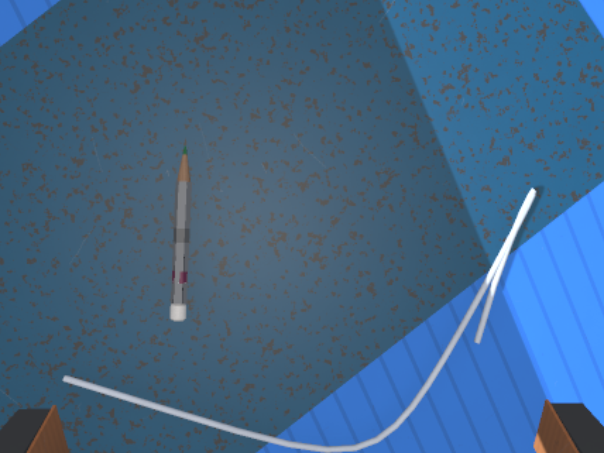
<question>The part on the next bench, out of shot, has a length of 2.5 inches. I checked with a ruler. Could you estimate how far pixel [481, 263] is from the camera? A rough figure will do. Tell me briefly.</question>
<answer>Approximately 12 inches.</answer>
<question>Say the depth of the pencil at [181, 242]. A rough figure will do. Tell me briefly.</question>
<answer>12 inches.</answer>
